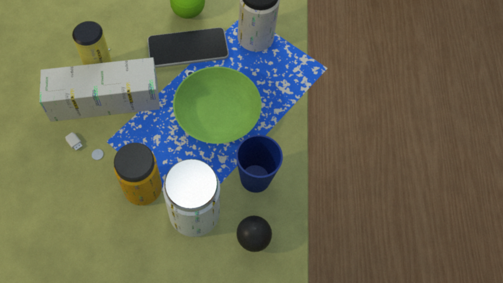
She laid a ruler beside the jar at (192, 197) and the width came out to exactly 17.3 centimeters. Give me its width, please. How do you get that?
True size = 17.3 cm (your figure)
There's nothing to calculate: the width is 17.3 cm.
